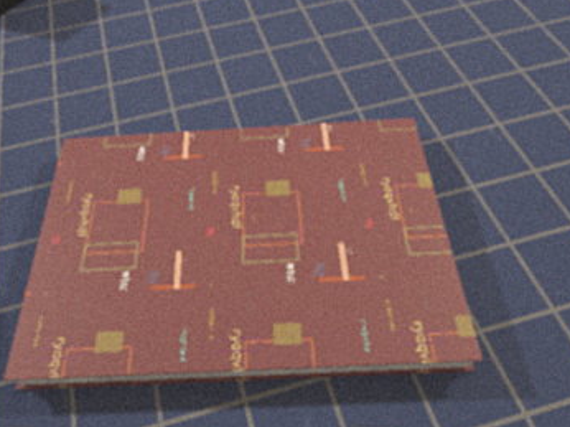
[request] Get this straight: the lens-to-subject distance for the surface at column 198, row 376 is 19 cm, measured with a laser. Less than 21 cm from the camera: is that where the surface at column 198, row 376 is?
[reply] Yep.
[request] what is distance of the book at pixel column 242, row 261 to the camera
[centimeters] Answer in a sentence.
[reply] Seen from the camera, the book at pixel column 242, row 261 lies at a depth of 20.4 cm.
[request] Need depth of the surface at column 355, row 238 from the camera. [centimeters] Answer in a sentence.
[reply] The depth of the surface at column 355, row 238 is 20.9 cm.
